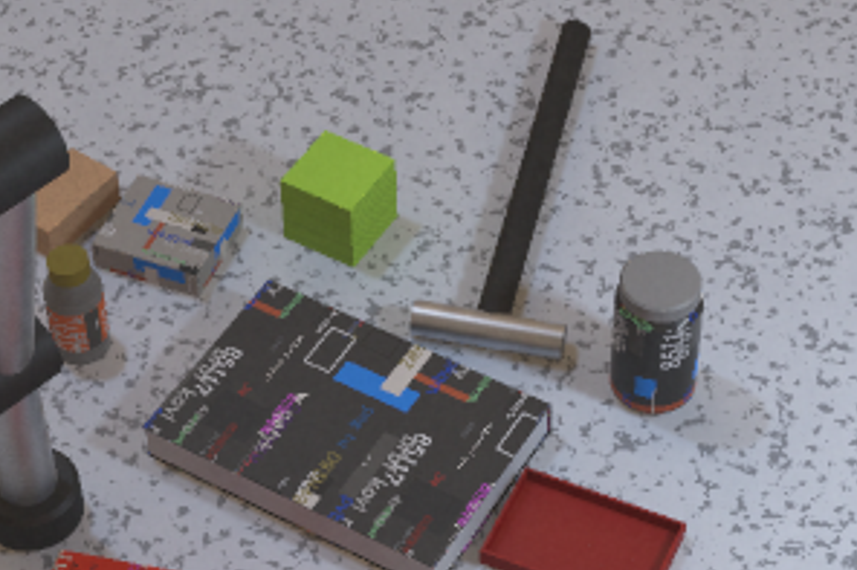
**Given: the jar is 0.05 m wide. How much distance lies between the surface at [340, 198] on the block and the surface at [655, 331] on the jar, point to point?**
0.24 m.

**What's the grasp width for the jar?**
0.05 m.

